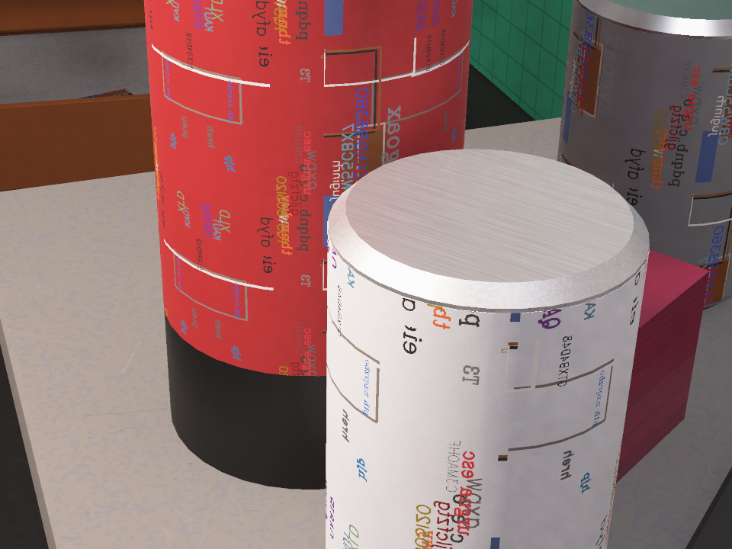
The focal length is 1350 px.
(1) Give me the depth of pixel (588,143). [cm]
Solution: ~46.1 cm
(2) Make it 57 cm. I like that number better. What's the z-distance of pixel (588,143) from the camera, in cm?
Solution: ~46.1 cm
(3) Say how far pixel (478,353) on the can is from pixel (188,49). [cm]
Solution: ~11.2 cm
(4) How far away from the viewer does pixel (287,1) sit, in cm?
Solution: ~31.9 cm
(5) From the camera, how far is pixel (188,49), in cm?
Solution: ~33.7 cm
